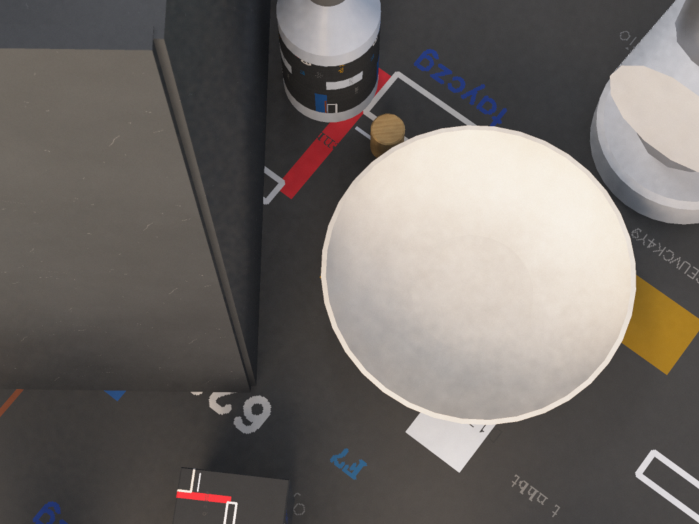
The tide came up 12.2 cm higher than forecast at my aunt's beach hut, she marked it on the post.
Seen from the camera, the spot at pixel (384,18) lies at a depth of 100.9 cm.
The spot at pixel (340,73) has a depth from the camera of 91.5 cm.
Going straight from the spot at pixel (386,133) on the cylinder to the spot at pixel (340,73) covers 5.7 cm.
